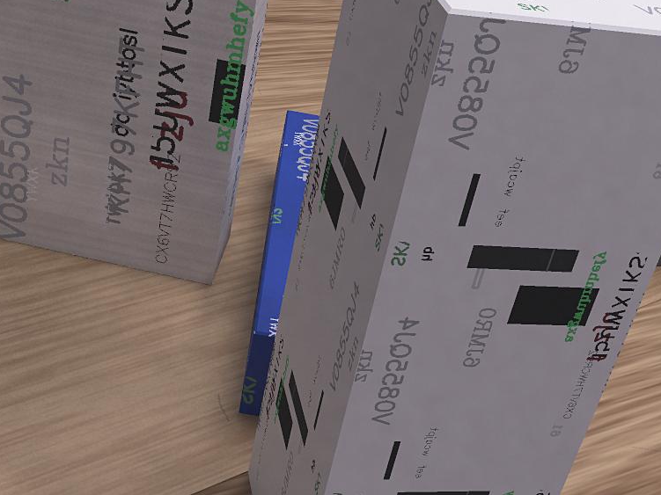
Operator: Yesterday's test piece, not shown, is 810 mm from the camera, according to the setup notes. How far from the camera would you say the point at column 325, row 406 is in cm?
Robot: 26.3
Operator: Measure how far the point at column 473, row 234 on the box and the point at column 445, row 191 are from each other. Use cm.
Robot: 1.3
